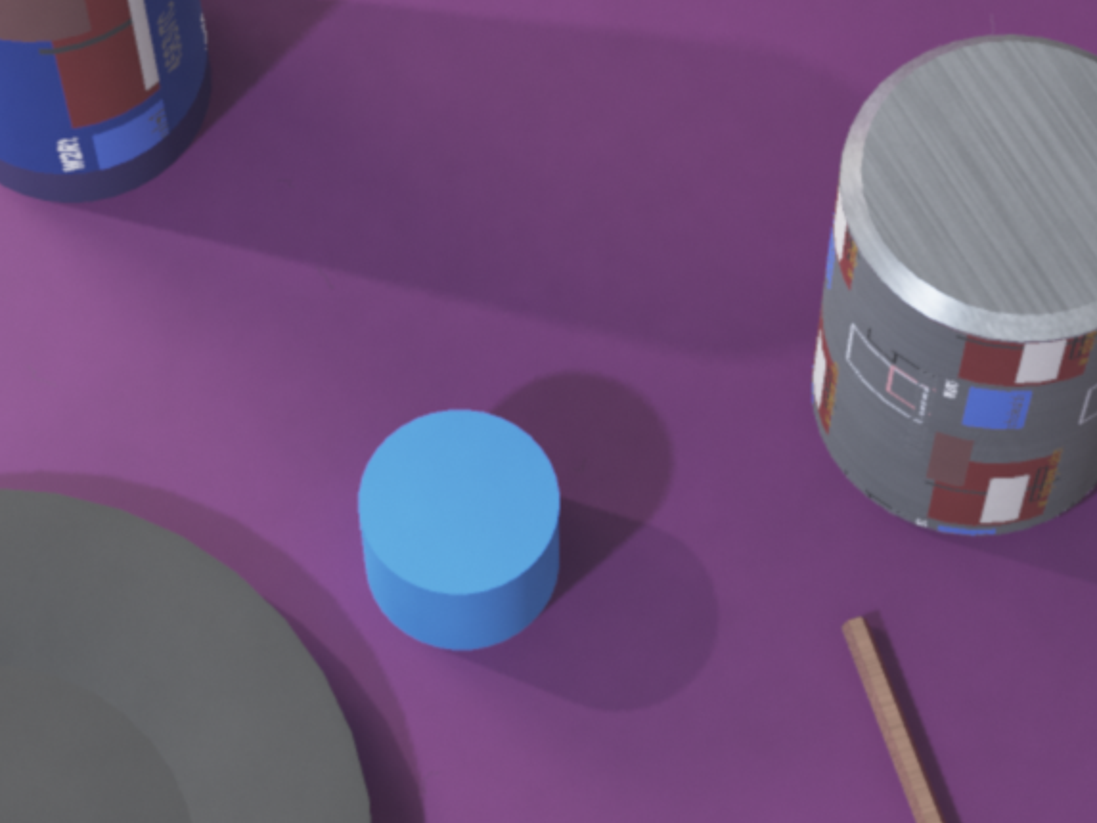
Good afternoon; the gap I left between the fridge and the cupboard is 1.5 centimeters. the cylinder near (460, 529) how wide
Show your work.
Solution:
Depth ≈ 82.2 cm
Opposite edges: (362, 529), (558, 529)
Size in the image = 558 − 362 = 196 px
Focal length ≈ 3660 px
True size = depth × size in the image ÷ focal length = 82.2 × 196 ÷ 3660 = 4.4 cm
